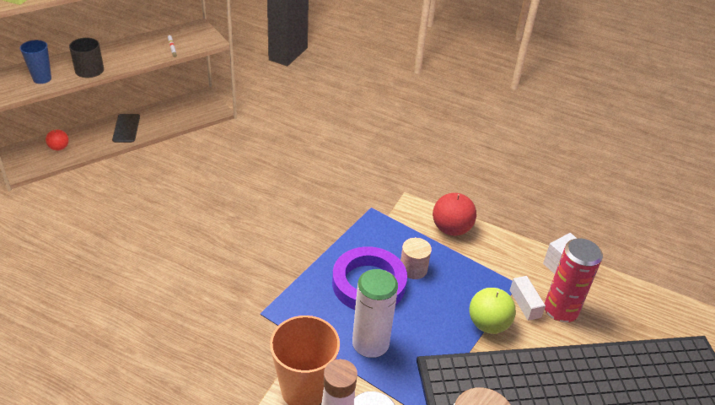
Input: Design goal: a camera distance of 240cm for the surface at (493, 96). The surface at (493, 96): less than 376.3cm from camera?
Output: Yep.
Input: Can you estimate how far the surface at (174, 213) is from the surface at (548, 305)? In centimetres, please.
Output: 141.5cm.
